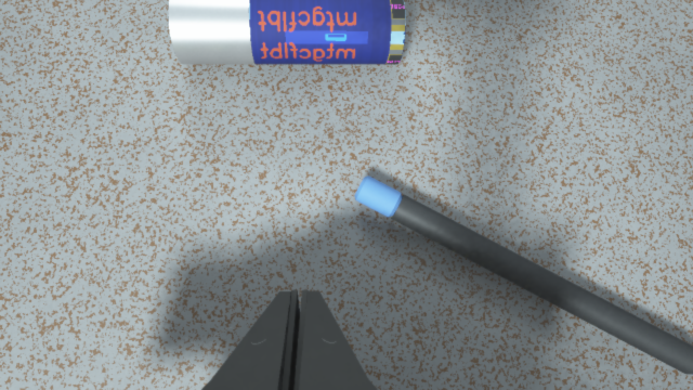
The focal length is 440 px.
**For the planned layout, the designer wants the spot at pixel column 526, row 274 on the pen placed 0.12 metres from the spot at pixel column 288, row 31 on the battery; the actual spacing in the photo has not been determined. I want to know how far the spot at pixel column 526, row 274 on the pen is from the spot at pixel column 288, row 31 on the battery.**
The vector from the spot at pixel column 526, row 274 on the pen to the spot at pixel column 288, row 31 on the battery has a length of 0.101 metres.

